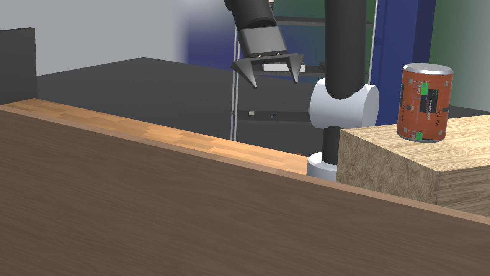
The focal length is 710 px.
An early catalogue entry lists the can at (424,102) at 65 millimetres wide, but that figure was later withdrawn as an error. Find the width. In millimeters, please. 73 millimetres
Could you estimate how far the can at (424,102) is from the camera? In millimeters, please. 1048 millimetres
